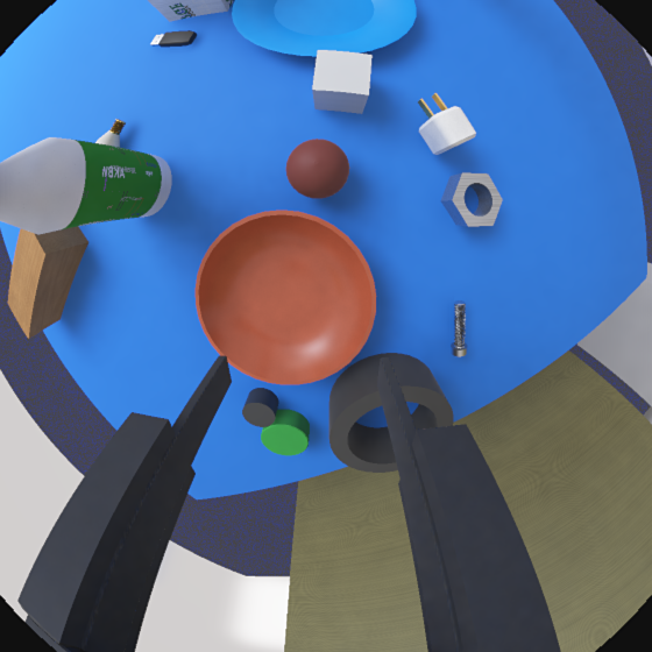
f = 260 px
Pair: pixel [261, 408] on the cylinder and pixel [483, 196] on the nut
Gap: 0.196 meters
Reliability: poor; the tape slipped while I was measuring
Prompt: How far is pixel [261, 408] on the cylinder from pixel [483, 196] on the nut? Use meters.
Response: roughly 0.251 meters

